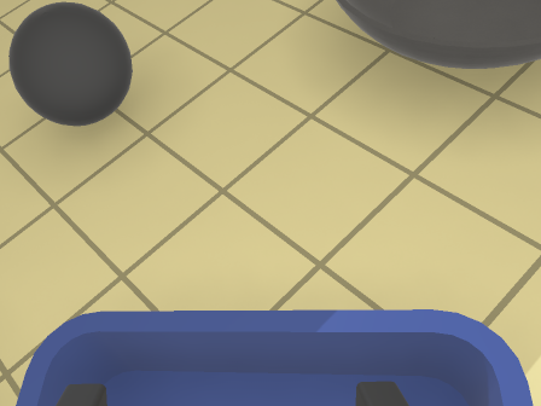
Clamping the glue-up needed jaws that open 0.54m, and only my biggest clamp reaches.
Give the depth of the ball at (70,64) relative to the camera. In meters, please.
0.229m.
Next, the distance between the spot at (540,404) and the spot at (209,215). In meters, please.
roughly 0.134m
